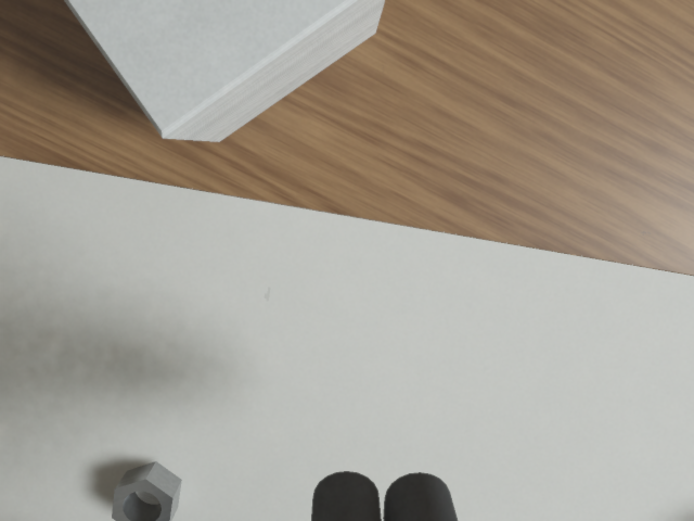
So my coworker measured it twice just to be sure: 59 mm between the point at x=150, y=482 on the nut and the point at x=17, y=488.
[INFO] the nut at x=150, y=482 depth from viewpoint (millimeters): 189
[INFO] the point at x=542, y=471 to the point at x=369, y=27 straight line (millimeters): 175
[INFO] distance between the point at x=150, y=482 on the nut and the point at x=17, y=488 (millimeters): 59
